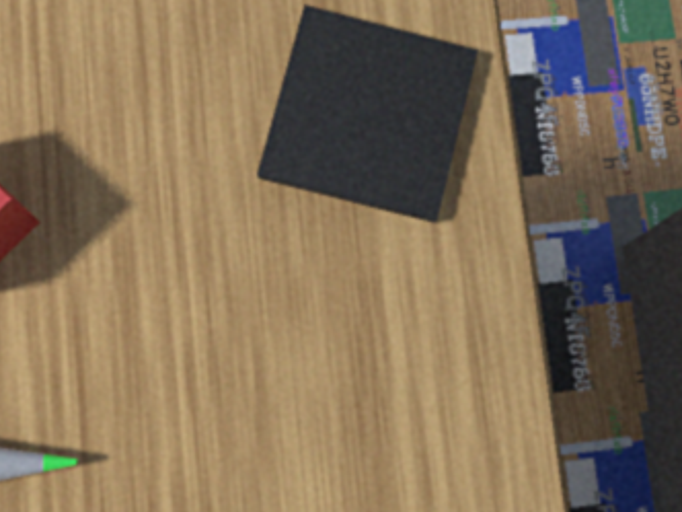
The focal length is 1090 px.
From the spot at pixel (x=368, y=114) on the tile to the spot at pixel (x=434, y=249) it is 51 mm.
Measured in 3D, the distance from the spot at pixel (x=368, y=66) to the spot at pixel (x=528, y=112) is 944 mm.
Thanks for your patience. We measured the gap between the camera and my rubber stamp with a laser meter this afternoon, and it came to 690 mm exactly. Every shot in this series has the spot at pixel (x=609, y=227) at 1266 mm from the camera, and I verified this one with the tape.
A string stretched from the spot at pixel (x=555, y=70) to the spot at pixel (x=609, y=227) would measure 200 mm.
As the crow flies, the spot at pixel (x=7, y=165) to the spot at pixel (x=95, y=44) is 51 mm.
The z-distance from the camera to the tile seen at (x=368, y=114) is 371 mm.
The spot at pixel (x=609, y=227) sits 1266 mm from the camera.
